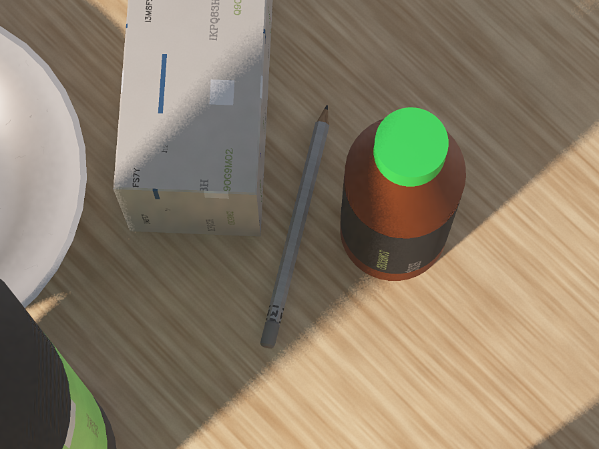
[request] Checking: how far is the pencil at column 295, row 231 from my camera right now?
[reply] 767 millimeters
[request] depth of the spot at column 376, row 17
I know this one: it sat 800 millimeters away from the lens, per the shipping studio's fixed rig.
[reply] 800 millimeters
